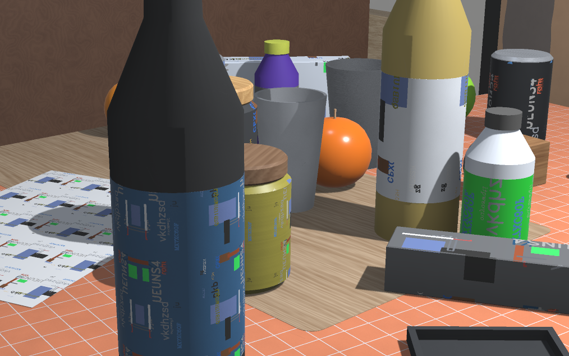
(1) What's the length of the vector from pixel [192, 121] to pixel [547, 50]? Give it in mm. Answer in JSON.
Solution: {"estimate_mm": 1008}
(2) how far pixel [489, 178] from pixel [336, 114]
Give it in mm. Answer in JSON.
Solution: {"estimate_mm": 298}
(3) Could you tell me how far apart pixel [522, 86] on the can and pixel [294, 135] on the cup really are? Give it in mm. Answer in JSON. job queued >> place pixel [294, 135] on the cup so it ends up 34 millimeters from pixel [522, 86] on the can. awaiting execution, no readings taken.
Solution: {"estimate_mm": 377}
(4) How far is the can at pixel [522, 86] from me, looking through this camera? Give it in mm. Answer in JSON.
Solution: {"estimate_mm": 1134}
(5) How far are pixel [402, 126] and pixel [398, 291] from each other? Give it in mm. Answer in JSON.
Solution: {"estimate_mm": 152}
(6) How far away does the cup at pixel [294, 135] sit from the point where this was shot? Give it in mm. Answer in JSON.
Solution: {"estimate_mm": 887}
